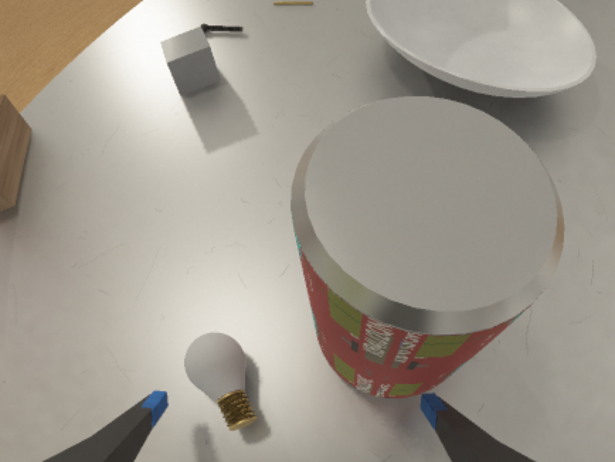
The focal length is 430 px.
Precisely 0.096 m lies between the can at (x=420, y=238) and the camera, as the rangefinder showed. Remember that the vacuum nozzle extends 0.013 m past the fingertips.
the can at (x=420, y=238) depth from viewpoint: 0.096 m
